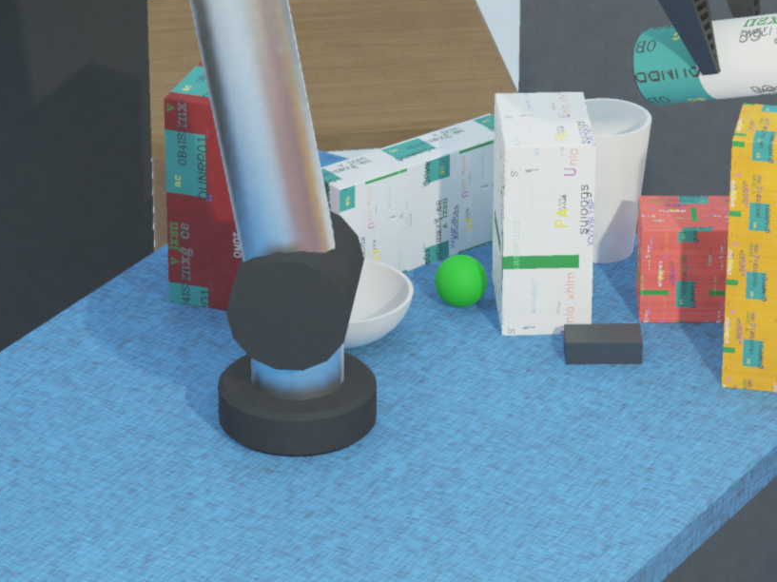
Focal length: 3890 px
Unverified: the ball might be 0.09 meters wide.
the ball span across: 0.04 meters
